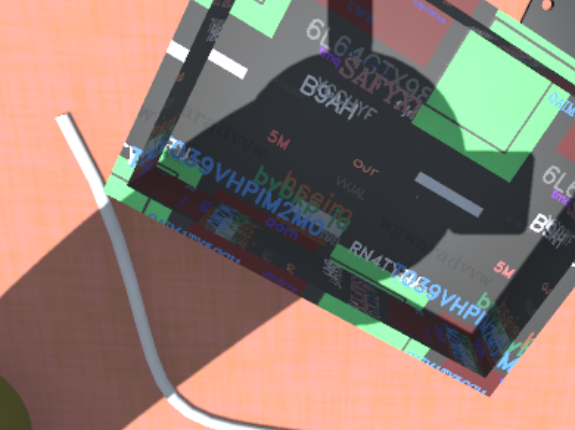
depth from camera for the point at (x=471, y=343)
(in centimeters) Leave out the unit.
23
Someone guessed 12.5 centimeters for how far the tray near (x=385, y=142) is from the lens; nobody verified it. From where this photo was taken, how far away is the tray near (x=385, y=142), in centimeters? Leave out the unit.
21.8
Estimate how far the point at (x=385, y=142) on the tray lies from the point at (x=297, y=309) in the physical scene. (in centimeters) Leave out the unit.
7.6
